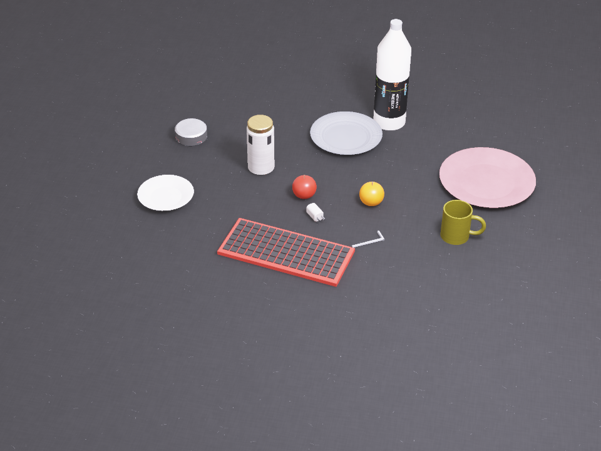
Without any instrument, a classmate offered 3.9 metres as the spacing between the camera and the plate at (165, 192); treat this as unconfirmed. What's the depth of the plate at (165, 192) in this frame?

about 2.84 metres

